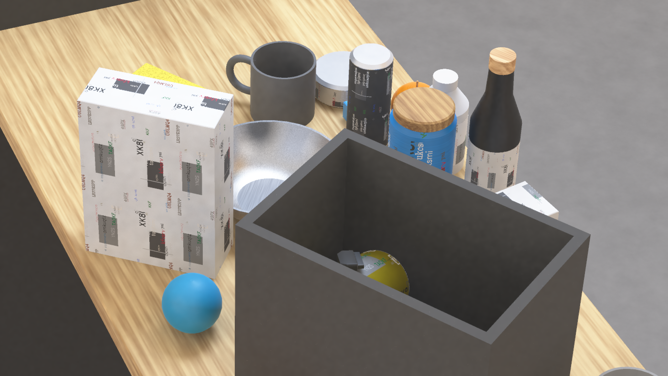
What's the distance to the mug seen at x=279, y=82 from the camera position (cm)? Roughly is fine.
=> approximately 248 cm
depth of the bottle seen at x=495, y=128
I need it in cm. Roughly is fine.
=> approximately 230 cm
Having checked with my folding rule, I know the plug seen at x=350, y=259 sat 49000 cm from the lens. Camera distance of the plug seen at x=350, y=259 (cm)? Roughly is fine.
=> 49000 cm can't be right. It looks like about 212 cm.
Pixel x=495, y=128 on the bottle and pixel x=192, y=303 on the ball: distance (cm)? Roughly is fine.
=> approximately 40 cm
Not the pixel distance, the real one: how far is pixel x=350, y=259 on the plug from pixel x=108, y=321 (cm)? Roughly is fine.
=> approximately 31 cm
